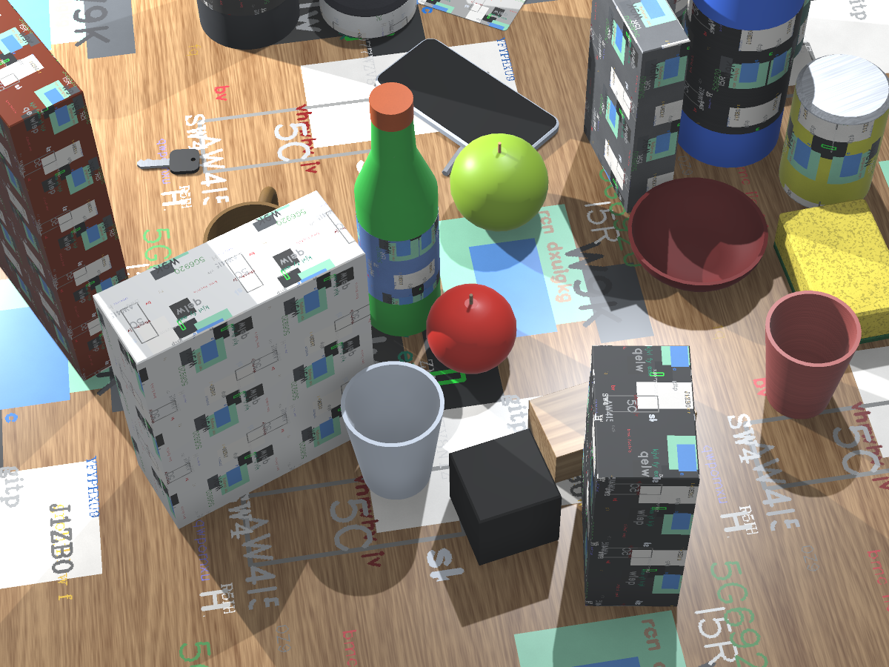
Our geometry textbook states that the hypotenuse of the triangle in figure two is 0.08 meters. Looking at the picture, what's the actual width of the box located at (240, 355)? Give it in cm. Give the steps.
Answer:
Depth ~ 128.2 cm
Opposite edges: (125, 417), (368, 302)
Apparent span = sqrt((368 - 125)**2 + (417 - 302)**2) = 269 px
Focal length ~ 1880 px
Physical span = depth * apparent span / focal length = 128.2 * 269 / 1880 = 18.3 cm
